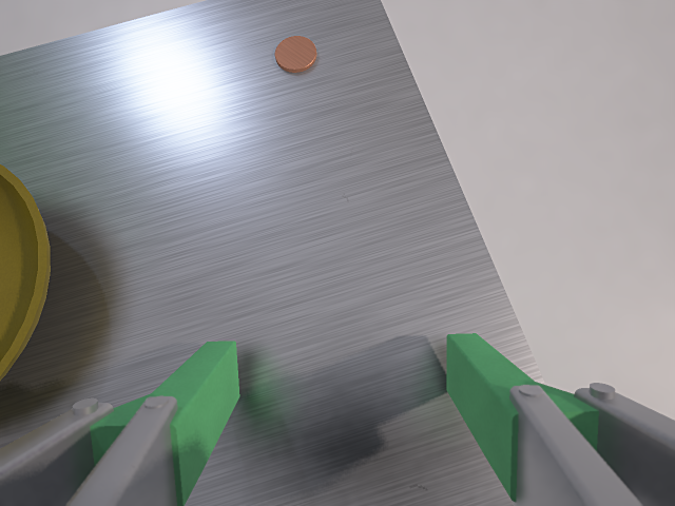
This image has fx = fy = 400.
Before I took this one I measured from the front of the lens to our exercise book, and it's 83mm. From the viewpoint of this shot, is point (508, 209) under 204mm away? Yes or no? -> yes
